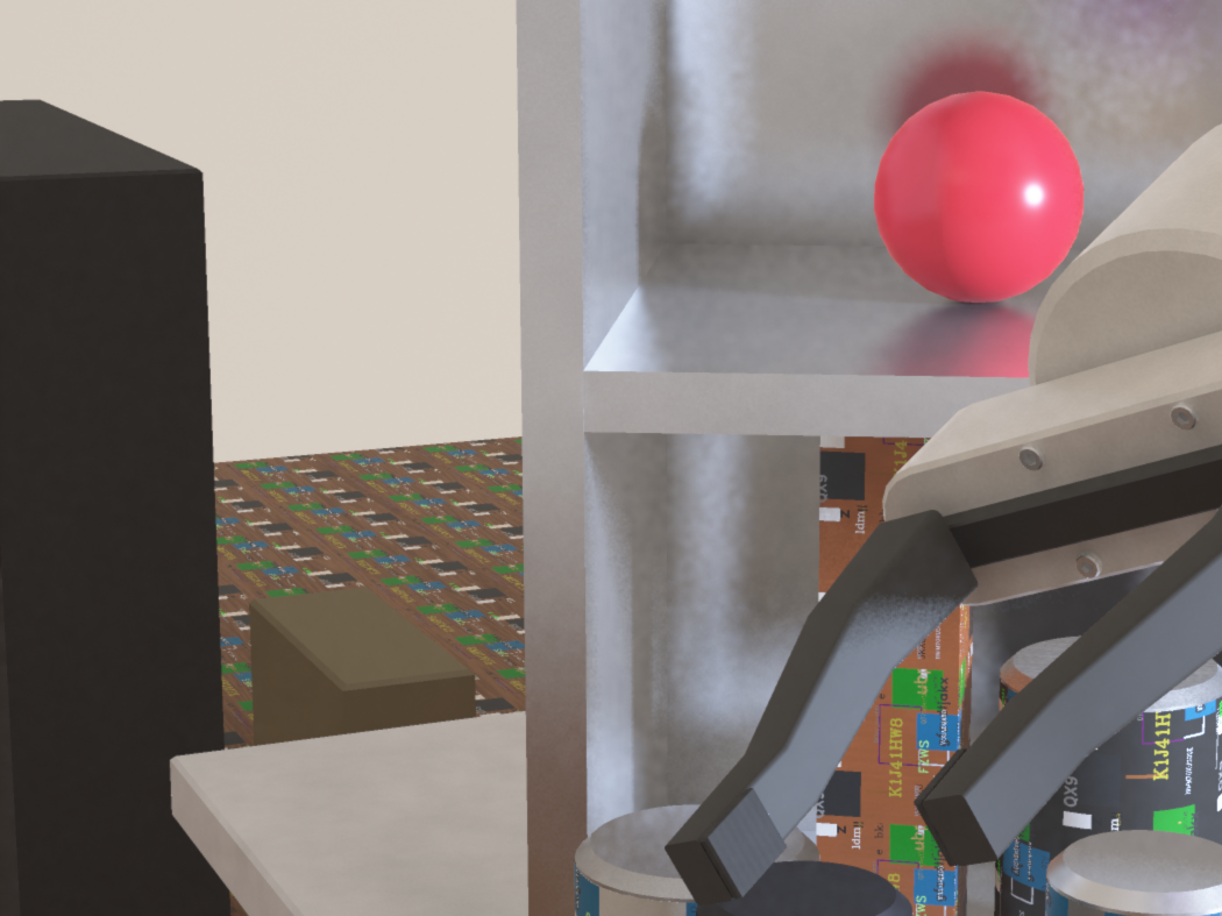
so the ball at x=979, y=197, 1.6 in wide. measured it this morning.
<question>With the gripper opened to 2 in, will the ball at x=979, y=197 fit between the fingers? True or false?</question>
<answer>true</answer>
